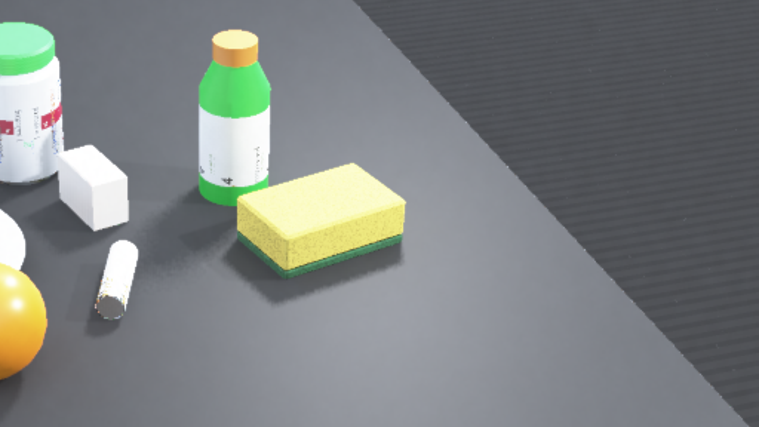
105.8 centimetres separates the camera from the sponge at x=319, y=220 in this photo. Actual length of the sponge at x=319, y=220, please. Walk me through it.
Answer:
Depth ≈ 105.8 cm, as given
Edge pixels: (244, 243), (397, 197)
Size in the image = √((397 - 244)² + (243 - 197)²) = 160 px
Focal length ≈ 1600 px
Actual size = depth · size in the image / focal length = 105.8 · 160 / 1600 = 10.6 cm
